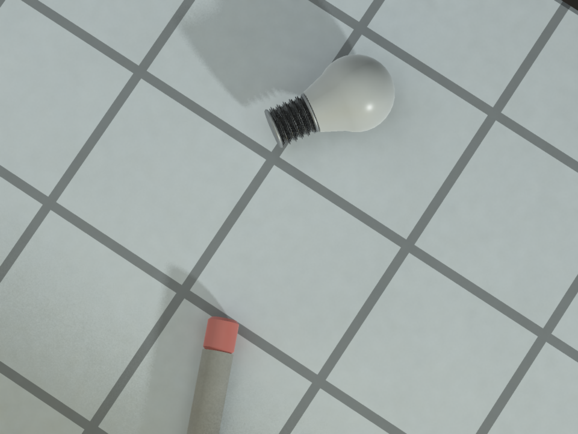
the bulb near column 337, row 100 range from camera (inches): 23.1
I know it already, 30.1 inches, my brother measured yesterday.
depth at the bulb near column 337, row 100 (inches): 30.1
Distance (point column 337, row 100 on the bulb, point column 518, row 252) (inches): 4
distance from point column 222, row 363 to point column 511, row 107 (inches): 6.6
